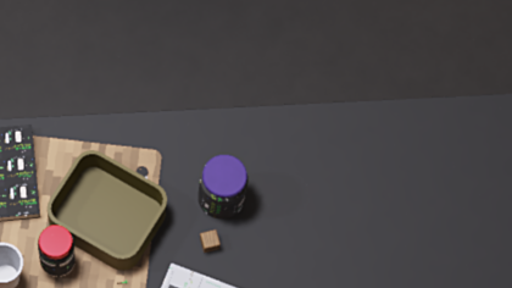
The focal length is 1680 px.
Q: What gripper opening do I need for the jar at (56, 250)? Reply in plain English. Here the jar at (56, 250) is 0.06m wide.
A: 0.06m wide.
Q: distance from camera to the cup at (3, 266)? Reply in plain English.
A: The camera is 2.96m from the cup at (3, 266).
